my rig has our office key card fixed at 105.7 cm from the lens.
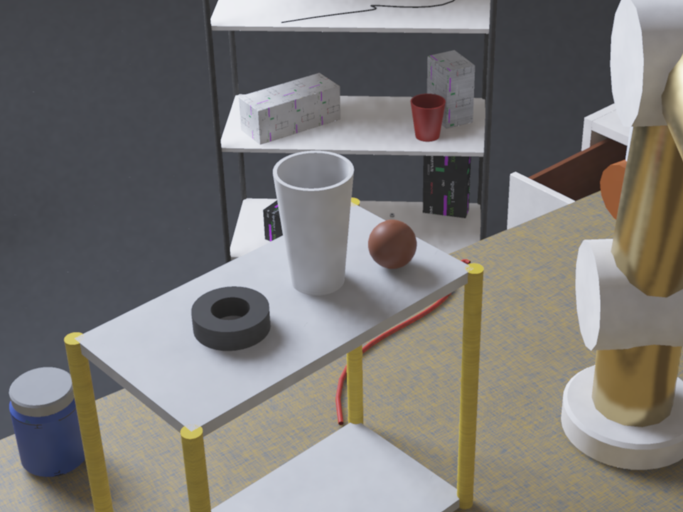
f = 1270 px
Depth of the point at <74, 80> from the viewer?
roughly 391.5 cm
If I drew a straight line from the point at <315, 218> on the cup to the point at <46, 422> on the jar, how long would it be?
roughly 40.8 cm
